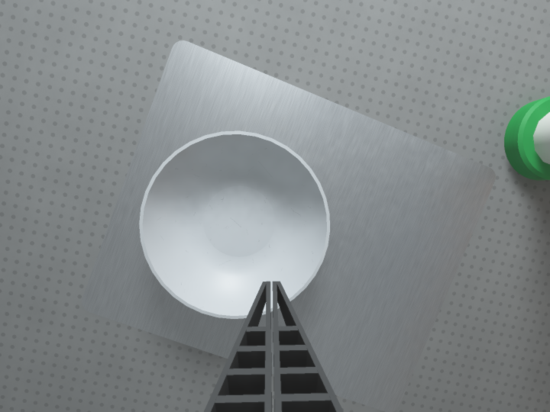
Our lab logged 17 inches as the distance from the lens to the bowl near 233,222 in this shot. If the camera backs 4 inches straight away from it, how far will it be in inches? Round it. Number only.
21

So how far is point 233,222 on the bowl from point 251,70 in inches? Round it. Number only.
9

